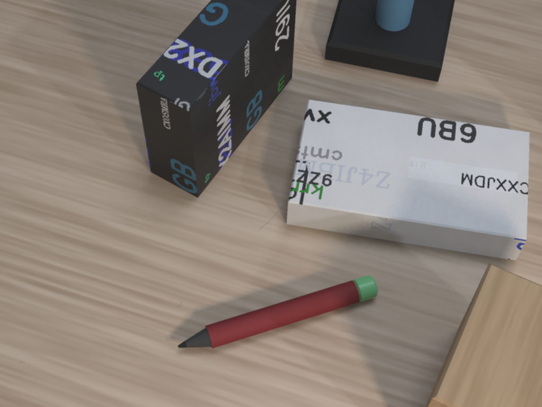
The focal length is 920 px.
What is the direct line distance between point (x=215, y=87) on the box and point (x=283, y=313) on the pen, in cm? Around 10.2 centimetres.
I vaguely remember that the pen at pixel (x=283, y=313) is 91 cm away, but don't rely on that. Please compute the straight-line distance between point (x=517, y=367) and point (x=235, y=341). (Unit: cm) Close to 12.4 centimetres.
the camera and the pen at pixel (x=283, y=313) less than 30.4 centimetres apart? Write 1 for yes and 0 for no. 0
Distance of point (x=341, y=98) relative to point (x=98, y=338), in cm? About 17.5 centimetres.
